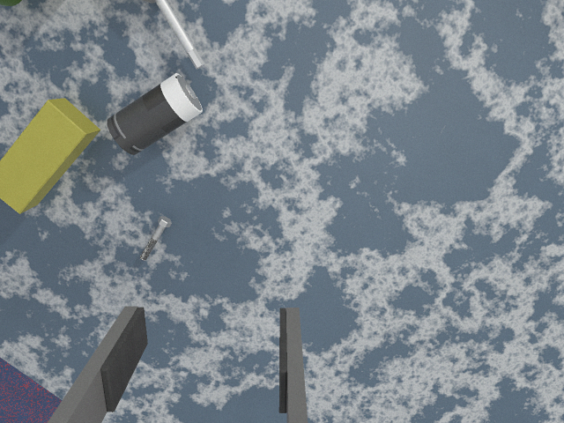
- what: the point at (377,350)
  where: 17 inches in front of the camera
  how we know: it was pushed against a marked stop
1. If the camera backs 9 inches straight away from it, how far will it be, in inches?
26
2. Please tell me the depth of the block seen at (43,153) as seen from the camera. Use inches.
13.5
